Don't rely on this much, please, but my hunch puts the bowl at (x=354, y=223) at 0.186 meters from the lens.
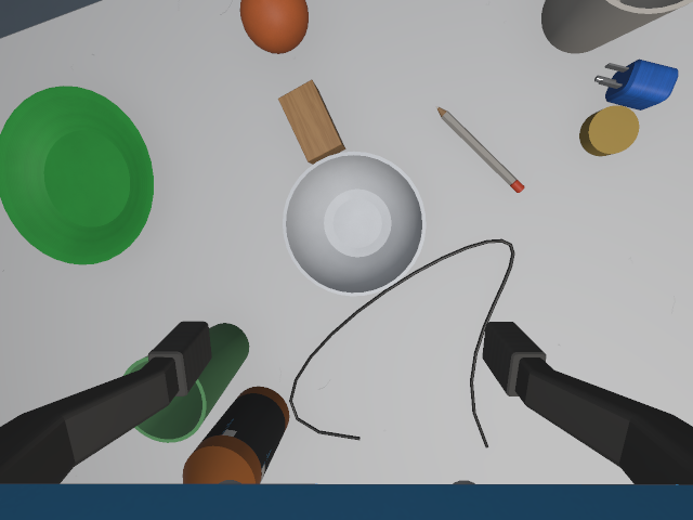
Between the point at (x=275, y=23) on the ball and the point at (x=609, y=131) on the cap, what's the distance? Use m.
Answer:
The Euclidean distance from the point at (x=275, y=23) on the ball to the point at (x=609, y=131) on the cap measures 0.285 meters.
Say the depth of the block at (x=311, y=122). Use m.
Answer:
The z-distance from the camera to the block at (x=311, y=122) is 0.315 meters.
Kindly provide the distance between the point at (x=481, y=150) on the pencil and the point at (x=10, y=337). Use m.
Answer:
Measured in 3D, the distance from the point at (x=481, y=150) on the pencil to the point at (x=10, y=337) is 0.55 meters.
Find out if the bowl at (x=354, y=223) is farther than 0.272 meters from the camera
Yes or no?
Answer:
Yes.
